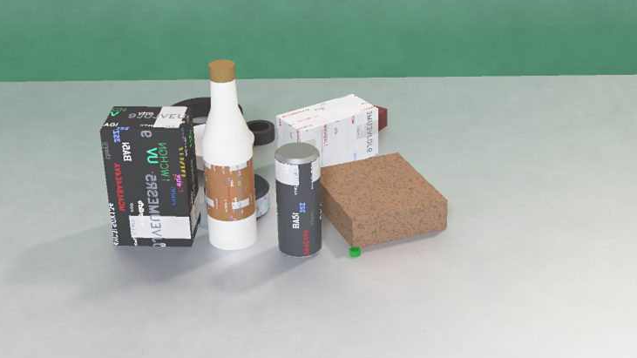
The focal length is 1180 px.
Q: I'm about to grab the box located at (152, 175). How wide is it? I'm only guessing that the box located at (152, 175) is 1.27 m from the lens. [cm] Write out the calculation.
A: Depth ≈ 143.0 cm
Opposite edges: (106, 180), (196, 173)
Apparent span = √((196 - 106)² + (180 - 173)²) = 90 px
Actual span = depth · apparent span / focal length = 143.0 · 90 / 1180 = 10.9 cm
